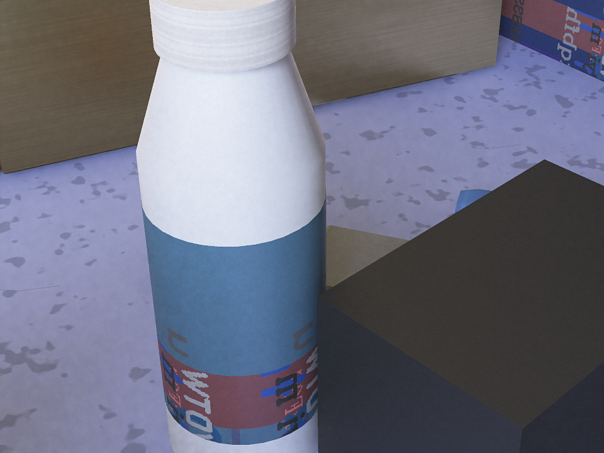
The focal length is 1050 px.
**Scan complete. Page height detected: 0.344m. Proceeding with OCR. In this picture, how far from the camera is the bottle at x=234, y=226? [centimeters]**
22.3

